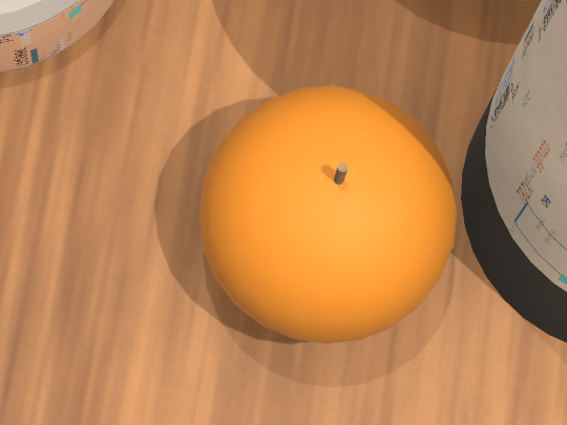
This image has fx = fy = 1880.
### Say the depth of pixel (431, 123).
52.3 centimeters

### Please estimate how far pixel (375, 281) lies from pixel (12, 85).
12.6 centimeters

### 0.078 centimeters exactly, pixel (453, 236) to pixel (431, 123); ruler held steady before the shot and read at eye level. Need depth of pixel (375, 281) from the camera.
45.6 centimeters

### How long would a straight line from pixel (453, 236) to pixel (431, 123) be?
About 5.7 centimeters, going by the photo. Is 0.078 centimeters a typo?

